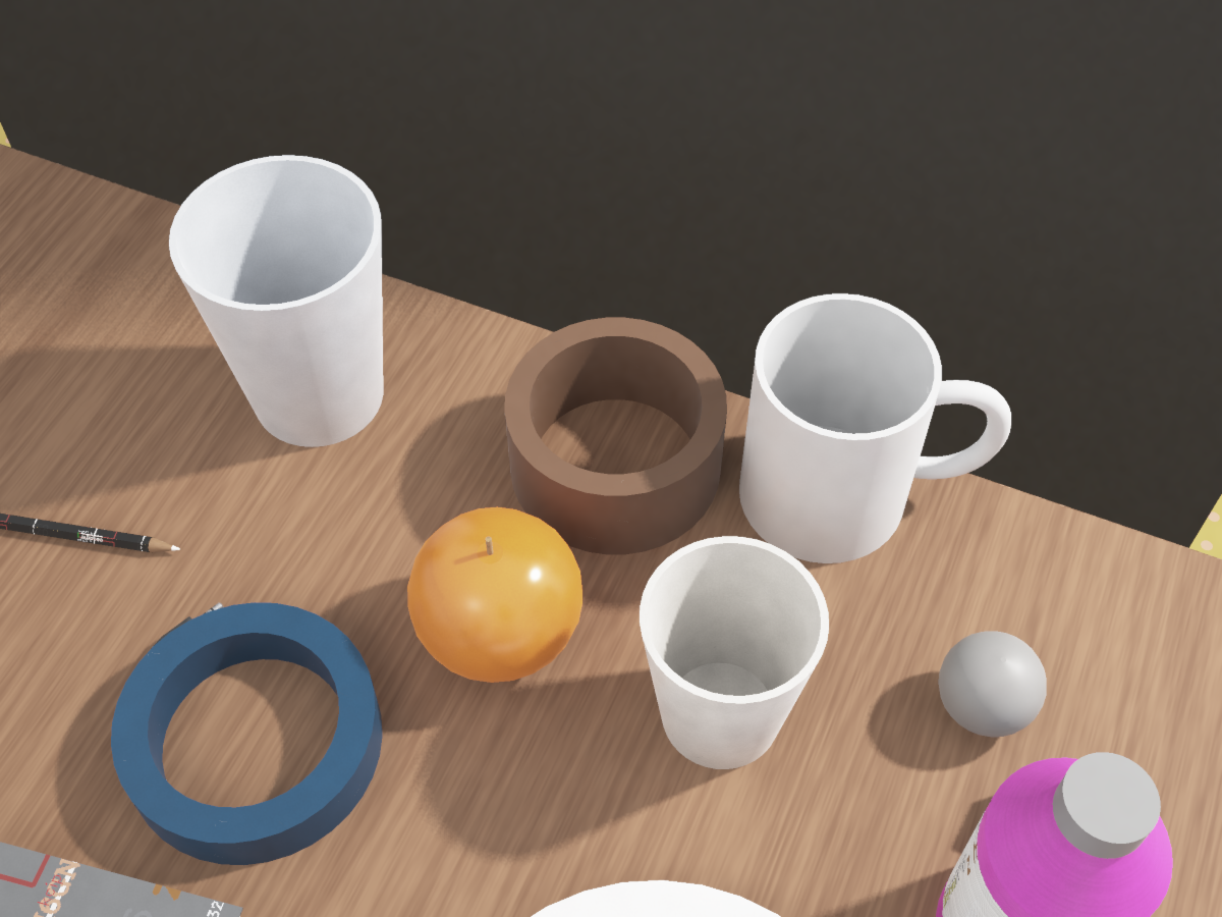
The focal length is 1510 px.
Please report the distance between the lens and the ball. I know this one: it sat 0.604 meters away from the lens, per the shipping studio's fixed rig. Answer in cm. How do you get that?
Distance ≈ 60.4 cm (from the question)
No estimate is needed, so the answer is 60.4 cm.
